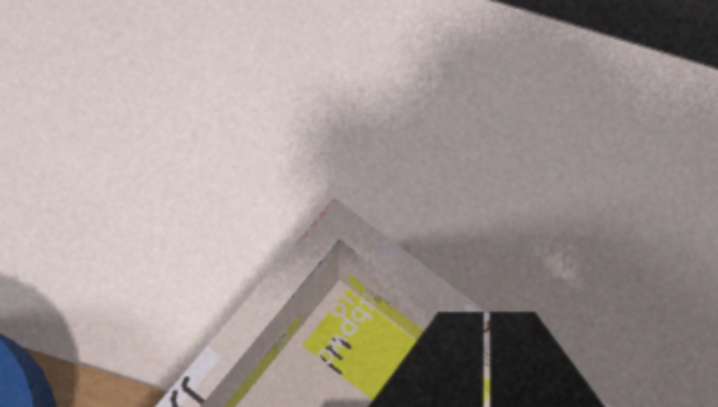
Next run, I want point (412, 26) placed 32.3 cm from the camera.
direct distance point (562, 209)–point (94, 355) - 13 cm.
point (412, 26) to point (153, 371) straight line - 12.1 cm.
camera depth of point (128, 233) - 25 cm.
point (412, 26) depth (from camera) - 27 cm.
